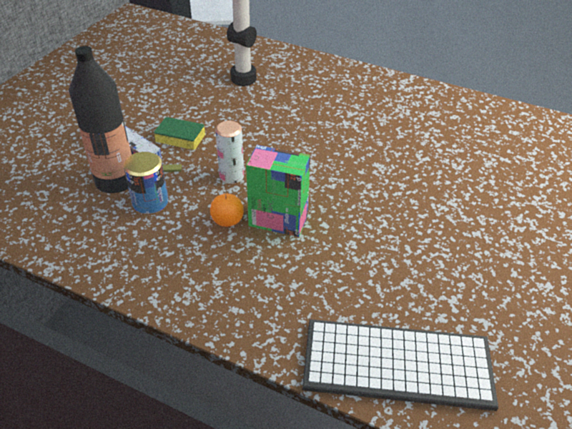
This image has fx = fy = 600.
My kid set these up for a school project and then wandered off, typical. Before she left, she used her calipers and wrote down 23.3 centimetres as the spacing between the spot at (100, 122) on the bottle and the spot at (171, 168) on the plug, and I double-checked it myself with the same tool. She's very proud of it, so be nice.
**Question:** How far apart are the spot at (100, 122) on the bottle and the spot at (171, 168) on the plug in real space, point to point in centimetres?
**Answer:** 23.3 centimeters

